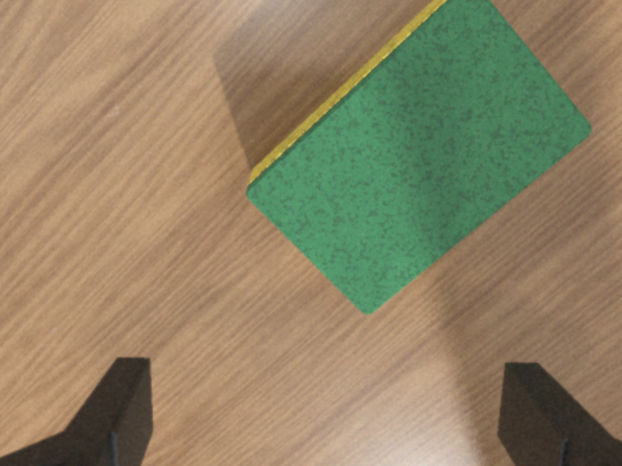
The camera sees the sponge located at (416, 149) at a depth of 19 centimetres.
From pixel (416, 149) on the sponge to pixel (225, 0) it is 9 centimetres.
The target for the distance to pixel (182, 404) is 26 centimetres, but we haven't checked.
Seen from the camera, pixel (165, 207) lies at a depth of 22 centimetres.
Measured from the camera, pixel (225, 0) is 20 centimetres away.
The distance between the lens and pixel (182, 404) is 25 centimetres.
